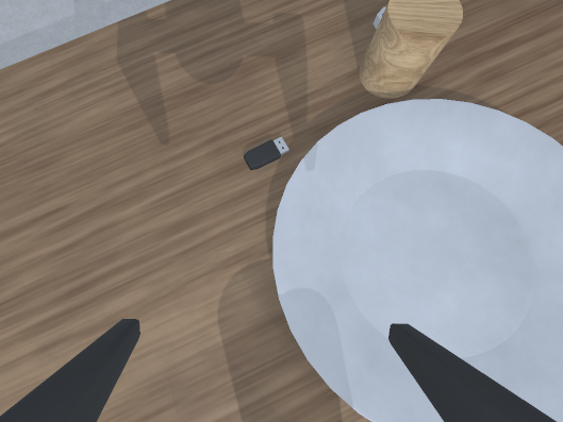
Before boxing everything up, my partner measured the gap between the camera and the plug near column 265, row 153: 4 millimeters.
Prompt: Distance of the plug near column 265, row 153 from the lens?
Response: Roughly 257 millimeters. The 4 millimeters figure must have the wrong number or unit.

